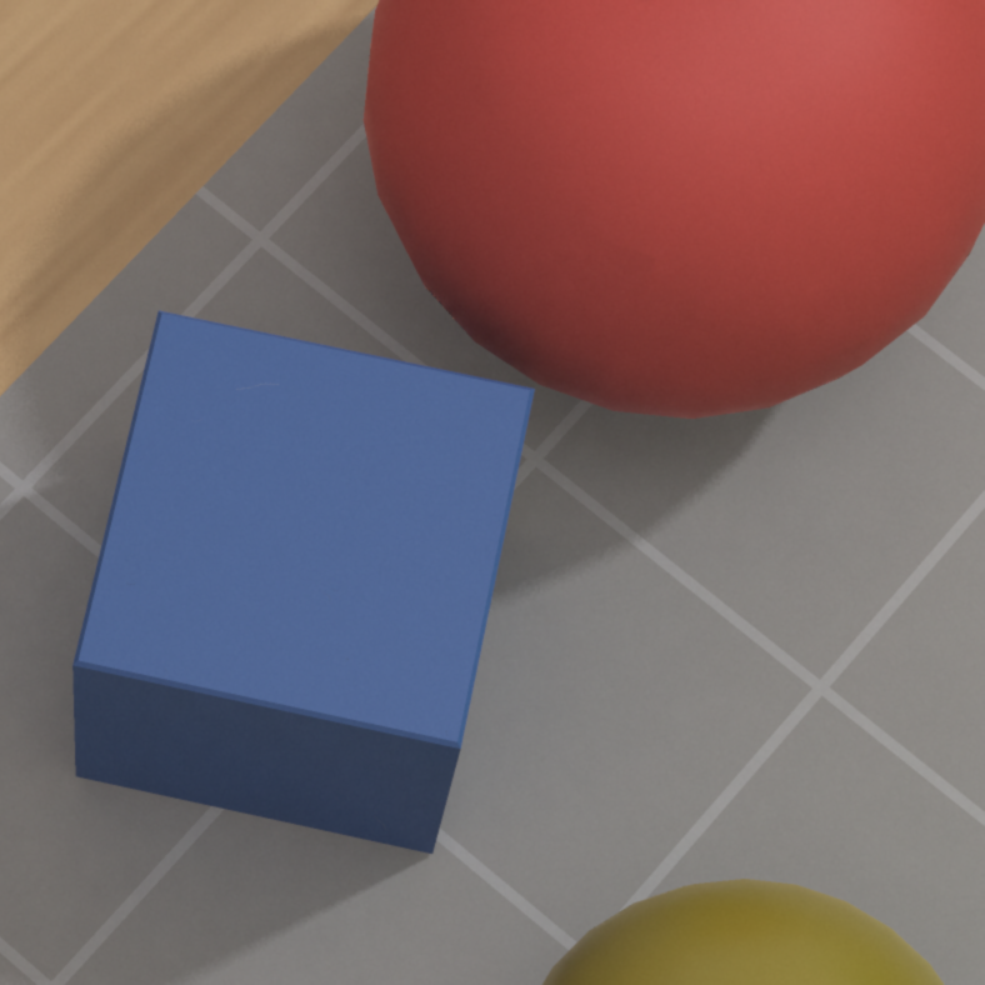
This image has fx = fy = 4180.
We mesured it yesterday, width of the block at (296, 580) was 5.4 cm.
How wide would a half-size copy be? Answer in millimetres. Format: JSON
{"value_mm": 27}
